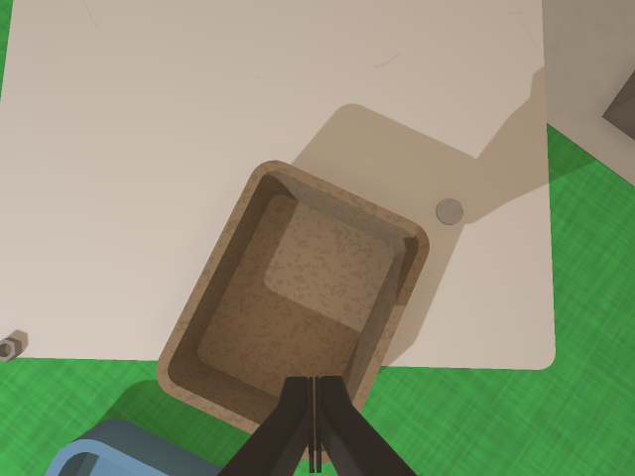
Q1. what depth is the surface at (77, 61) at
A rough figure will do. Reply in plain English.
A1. It's 29 cm away.

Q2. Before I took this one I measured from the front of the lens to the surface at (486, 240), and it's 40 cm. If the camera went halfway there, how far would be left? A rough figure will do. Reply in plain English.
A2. That would be 20 cm.

